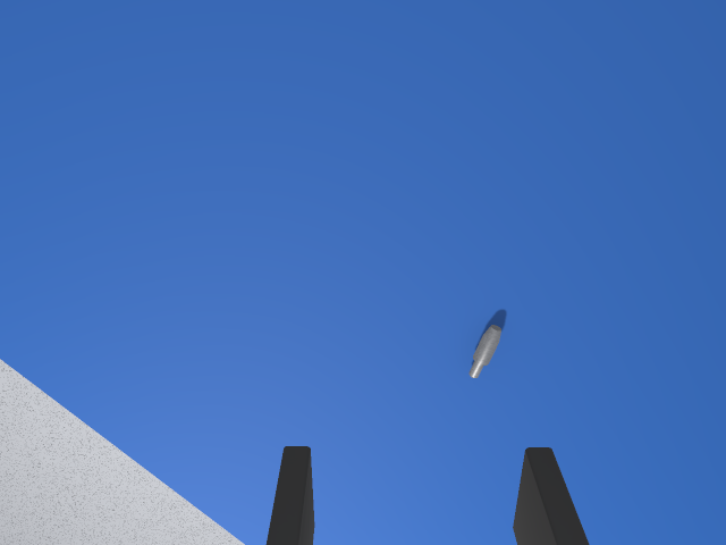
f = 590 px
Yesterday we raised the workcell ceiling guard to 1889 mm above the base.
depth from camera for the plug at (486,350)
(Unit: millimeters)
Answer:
315 mm
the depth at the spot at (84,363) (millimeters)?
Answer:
334 mm
